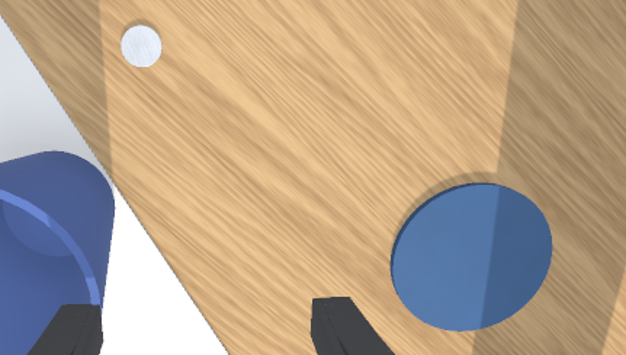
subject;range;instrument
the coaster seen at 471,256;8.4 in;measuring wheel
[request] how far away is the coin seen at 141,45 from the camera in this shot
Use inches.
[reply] about 6.1 in
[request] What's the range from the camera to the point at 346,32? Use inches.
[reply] about 6.9 in
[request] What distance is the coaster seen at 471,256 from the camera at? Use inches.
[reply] 8.4 in
